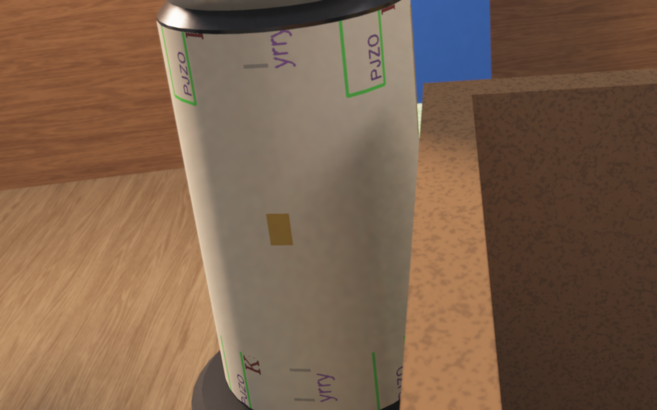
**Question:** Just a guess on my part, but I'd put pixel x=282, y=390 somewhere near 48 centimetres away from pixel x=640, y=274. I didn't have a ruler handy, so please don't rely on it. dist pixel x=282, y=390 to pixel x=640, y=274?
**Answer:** 10.1 centimetres

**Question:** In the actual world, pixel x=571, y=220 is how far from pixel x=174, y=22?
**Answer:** 10.6 centimetres

